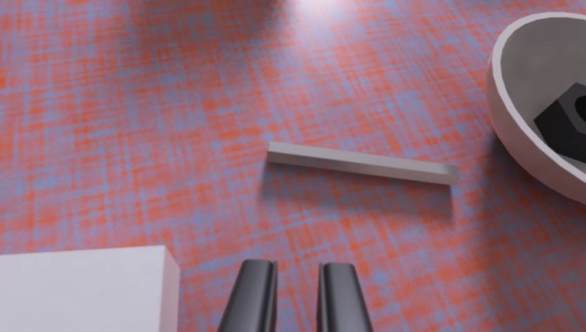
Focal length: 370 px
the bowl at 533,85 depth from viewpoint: 15.8 cm
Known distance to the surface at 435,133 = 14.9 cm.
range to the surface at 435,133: 14.9 cm
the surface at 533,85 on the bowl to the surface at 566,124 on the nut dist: 3 cm
